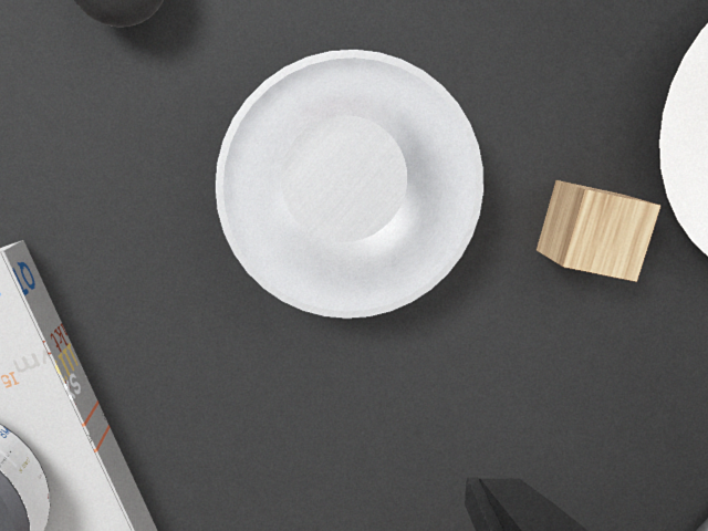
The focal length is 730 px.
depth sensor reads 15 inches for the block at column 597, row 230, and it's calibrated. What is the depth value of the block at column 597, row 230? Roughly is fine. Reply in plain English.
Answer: The block at column 597, row 230 has a depth from the camera of 15 inches.
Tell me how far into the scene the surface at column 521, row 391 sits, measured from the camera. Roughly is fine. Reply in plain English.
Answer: The surface at column 521, row 391 sits 17 inches from the camera.
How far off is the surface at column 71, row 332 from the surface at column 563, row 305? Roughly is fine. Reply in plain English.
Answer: As the crow flies, the surface at column 563, row 305 to the surface at column 71, row 332 is 11 inches.
